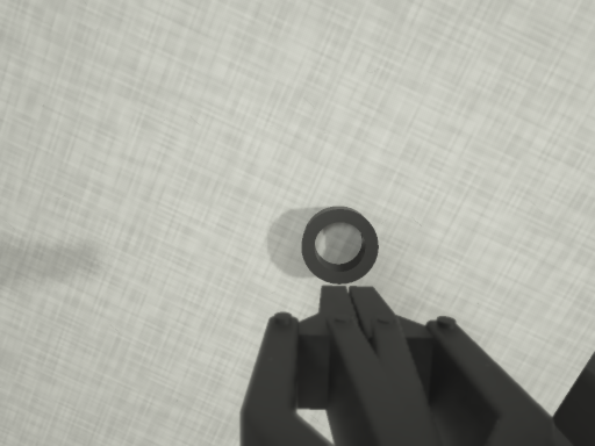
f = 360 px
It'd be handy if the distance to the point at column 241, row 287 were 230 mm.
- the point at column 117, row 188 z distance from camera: 252 mm
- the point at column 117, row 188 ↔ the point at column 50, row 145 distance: 54 mm
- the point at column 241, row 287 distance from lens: 257 mm
